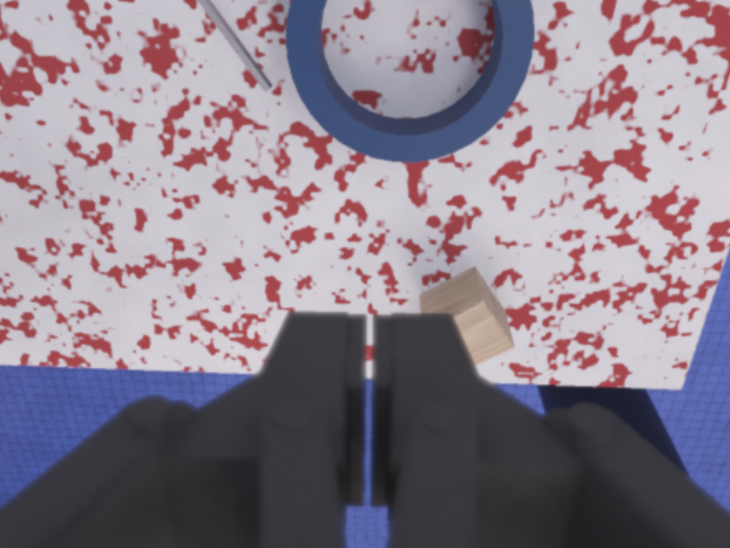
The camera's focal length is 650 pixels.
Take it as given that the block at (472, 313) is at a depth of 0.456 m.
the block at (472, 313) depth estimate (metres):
0.456
